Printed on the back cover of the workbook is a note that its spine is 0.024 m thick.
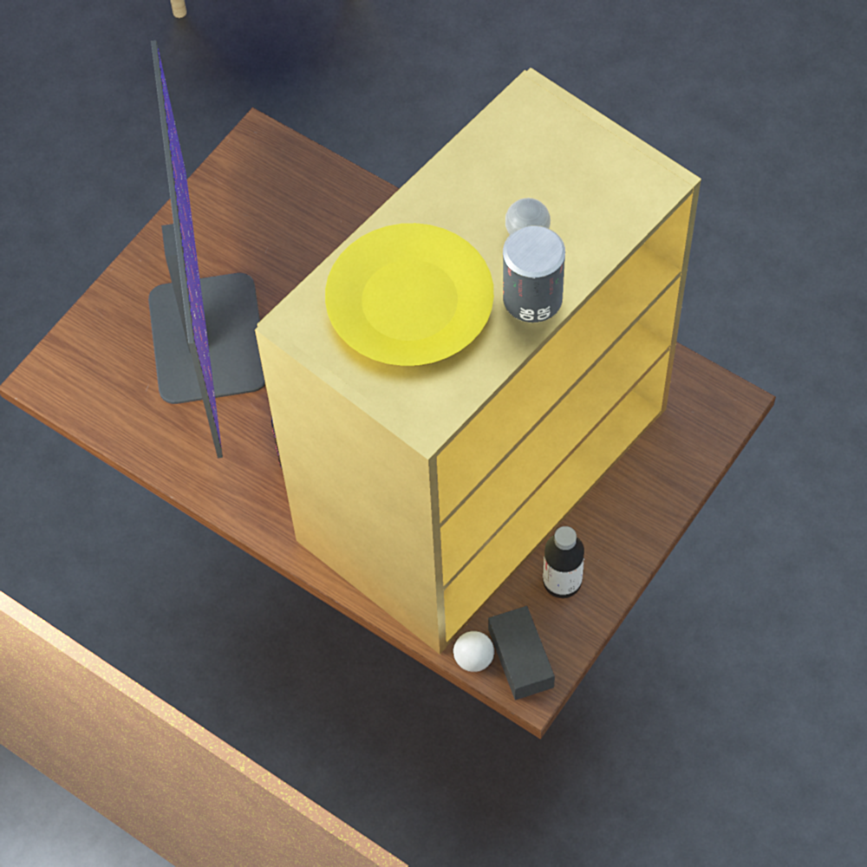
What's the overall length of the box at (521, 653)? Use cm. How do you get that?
Distance ≈ 287.1 cm
Edges: (506, 612), (536, 693)
Span in pixels = √((536 - 506)² + (693 - 612)²) = 86 px
Focal length ≈ 2020 px
Actual span = distance × span in pixels / focal length = 287.1 × 86 / 2020 = 12.2 cm
